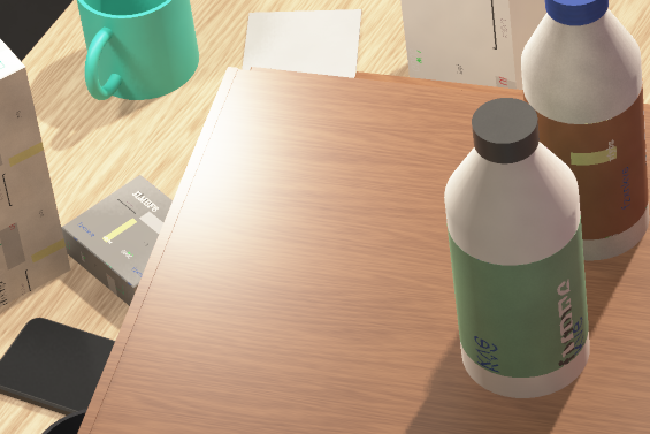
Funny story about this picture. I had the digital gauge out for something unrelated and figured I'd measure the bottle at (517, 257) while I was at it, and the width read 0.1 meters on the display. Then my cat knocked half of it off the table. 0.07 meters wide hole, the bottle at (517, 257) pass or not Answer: No.
